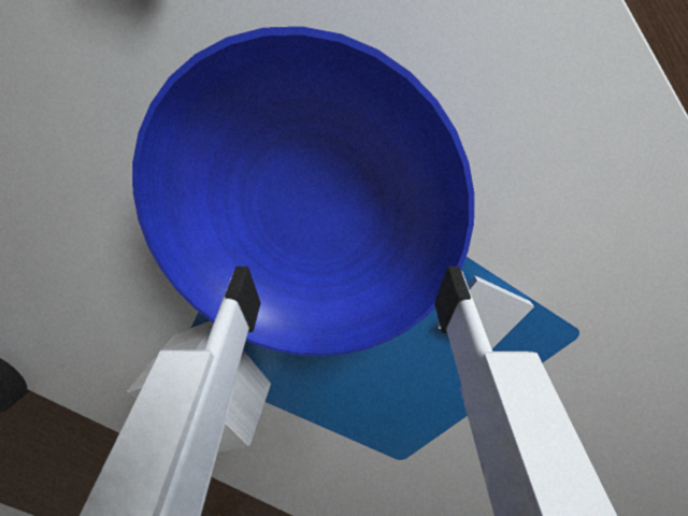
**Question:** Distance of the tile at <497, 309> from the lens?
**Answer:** 9.3 in.

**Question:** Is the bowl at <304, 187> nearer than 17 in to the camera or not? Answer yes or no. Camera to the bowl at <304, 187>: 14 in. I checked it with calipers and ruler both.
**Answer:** Yes.

